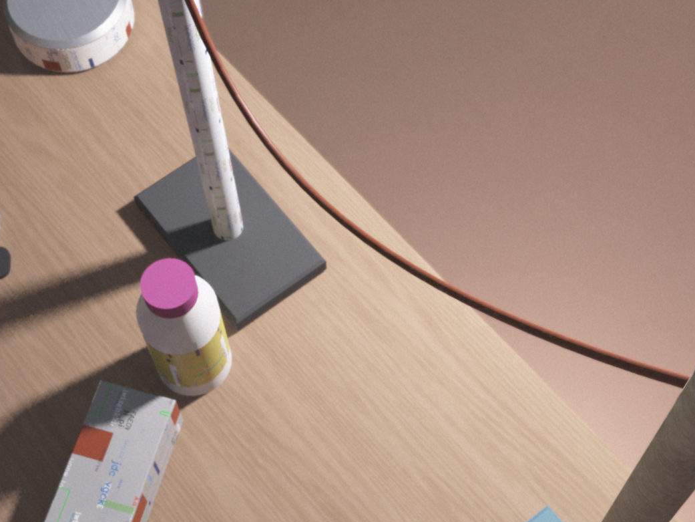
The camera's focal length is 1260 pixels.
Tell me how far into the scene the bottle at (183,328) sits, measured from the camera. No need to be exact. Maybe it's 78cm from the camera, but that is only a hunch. ~69cm
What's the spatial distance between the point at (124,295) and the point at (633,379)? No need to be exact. ~79cm
